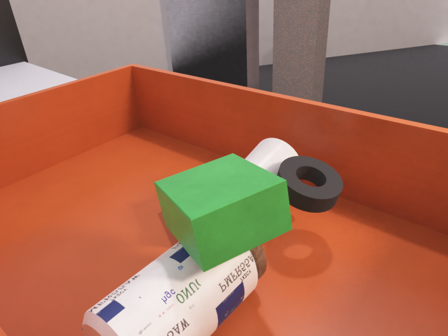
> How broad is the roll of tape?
The width across the roll of tape works out to 63 mm.
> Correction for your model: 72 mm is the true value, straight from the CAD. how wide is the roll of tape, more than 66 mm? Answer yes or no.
yes
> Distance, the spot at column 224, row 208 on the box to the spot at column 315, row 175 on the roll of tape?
As the crow flies, the spot at column 224, row 208 on the box to the spot at column 315, row 175 on the roll of tape is 189 mm.
